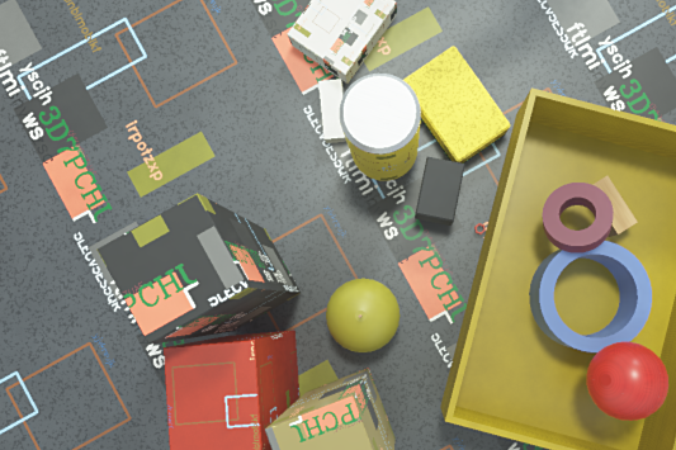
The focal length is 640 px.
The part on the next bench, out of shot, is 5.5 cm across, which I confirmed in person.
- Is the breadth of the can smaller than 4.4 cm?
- No.
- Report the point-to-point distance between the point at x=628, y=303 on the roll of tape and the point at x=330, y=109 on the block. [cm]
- 33.9 cm.
